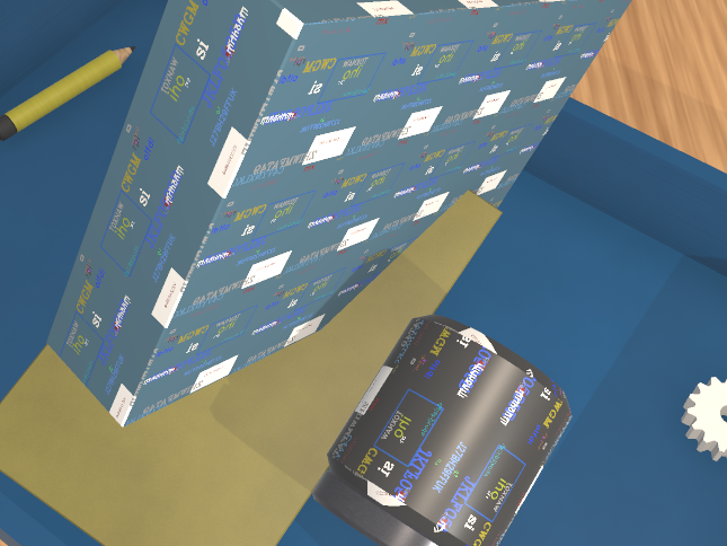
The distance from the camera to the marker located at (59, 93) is 0.695 metres.
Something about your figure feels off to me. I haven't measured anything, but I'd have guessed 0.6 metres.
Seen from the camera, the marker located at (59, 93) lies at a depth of 0.695 metres.
